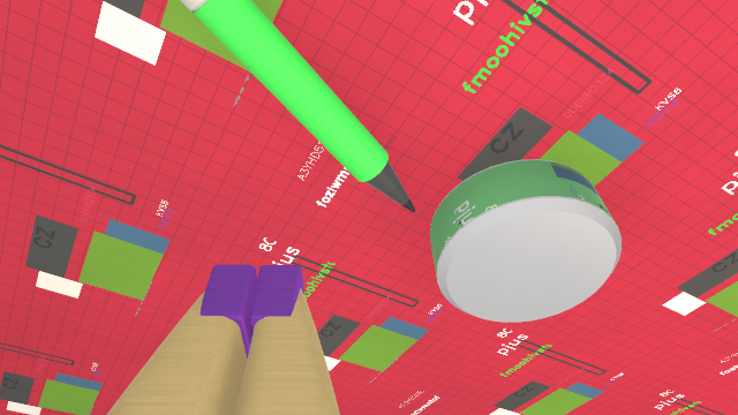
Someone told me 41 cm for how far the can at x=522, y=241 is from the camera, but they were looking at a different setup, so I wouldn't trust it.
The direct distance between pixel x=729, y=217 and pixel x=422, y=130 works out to 17 cm.
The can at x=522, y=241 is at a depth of 21 cm.
